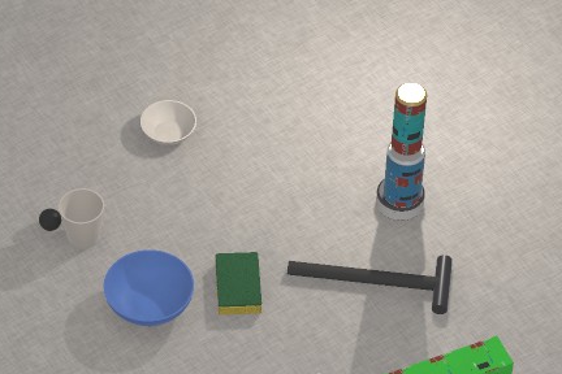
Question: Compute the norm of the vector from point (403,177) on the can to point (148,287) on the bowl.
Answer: Roughly 48 centimetres.

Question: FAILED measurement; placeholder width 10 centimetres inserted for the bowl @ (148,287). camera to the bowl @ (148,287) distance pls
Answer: Approximately 393 centimetres.

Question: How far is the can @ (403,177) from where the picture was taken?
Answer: The depth is 393 centimetres.

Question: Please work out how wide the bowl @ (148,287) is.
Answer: I'd say 15 centimetres.

